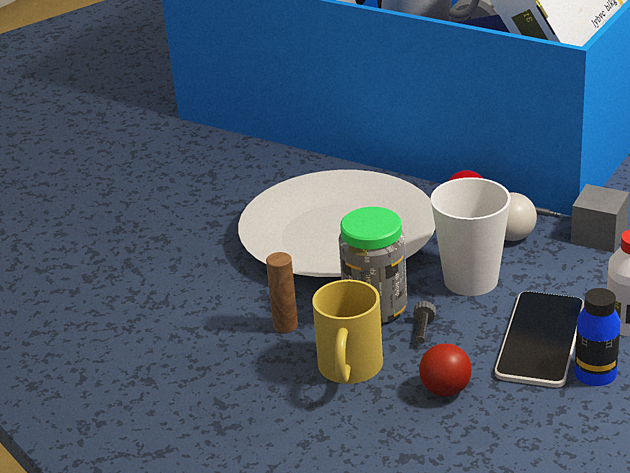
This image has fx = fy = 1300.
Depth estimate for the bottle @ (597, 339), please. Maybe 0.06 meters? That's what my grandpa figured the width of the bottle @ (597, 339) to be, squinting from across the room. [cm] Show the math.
Physical size ≈ 4.2 cm
Edge pixels: (576, 335), (618, 338)
Apparent size = √((618 − 576)² + (338 − 335)²) = 42 px
Distance = focal length × physical size / apparent size = 1300 × 4.2 / 42 = 130.0 cm
